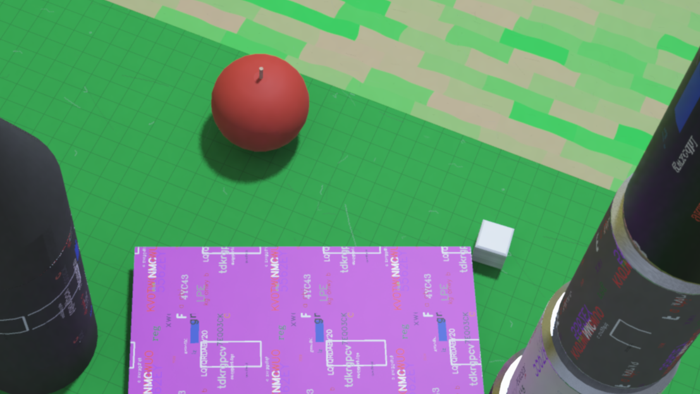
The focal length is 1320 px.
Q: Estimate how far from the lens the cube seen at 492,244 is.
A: approx. 33.2 inches
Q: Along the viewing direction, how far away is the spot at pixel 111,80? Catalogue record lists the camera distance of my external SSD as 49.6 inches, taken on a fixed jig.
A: approx. 35.7 inches
